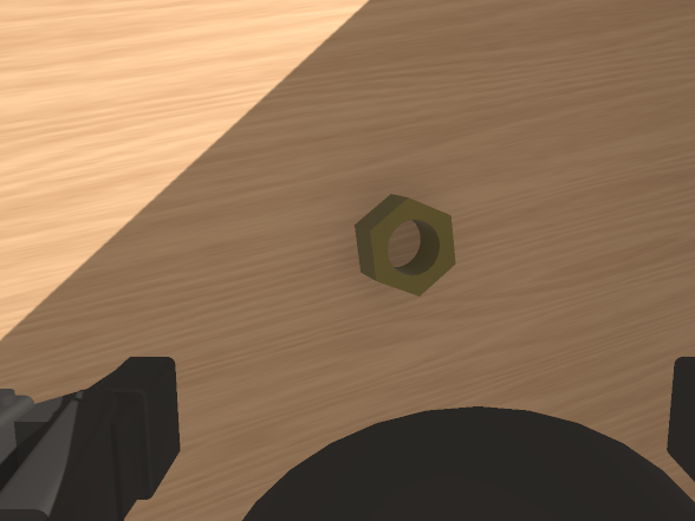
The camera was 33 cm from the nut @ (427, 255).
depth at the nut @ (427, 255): 33 cm.
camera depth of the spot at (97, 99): 28.2 cm.
